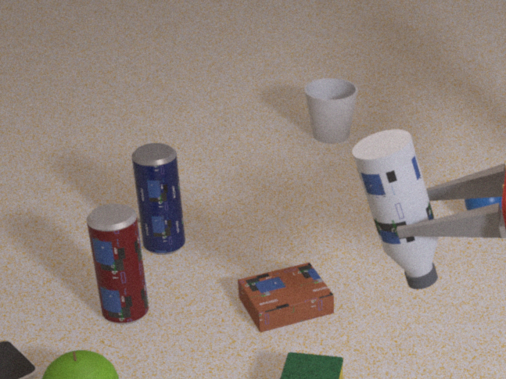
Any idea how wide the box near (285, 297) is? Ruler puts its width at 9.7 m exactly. I think there's been a mix-up: it looks like 9.7 cm, not 9.7 m.
